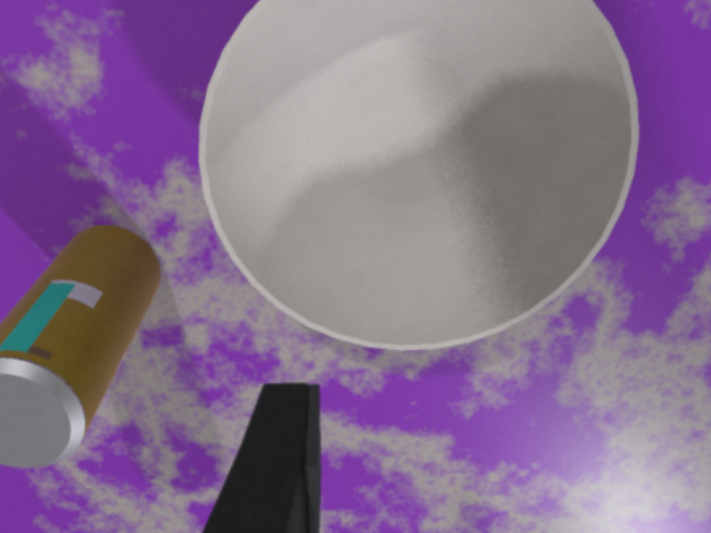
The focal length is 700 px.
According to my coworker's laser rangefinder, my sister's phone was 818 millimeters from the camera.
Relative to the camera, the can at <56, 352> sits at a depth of 266 millimeters.
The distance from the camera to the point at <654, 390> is 425 millimeters.
